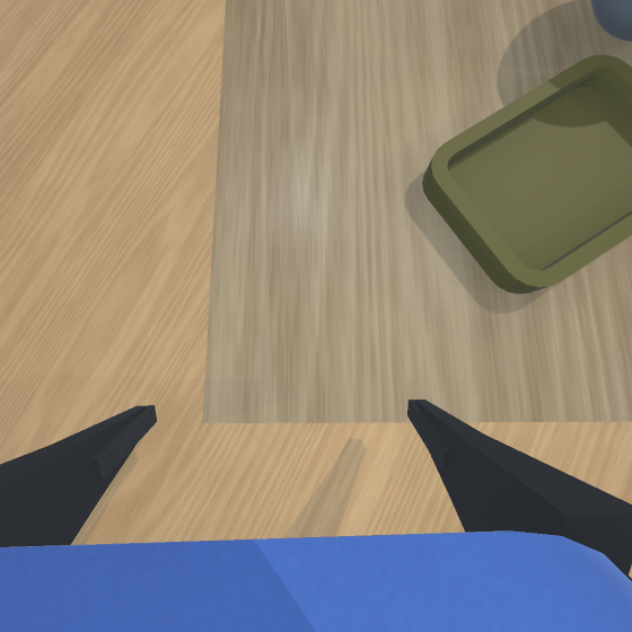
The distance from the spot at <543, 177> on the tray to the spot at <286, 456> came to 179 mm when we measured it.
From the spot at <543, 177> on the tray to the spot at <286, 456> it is 179 mm.
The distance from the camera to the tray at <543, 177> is 133 mm.
